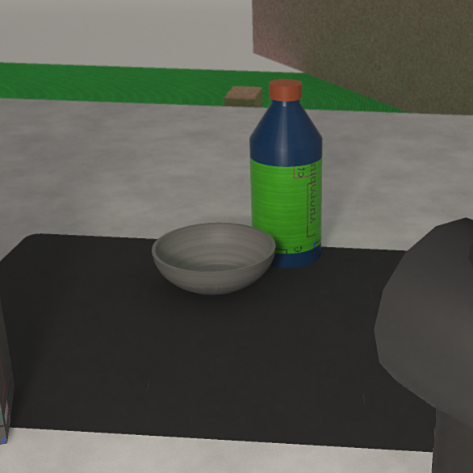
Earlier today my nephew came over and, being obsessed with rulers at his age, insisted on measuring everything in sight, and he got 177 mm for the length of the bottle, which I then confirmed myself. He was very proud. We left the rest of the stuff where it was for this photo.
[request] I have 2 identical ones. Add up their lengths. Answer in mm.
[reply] 354 mm
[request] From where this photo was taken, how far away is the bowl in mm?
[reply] 790 mm
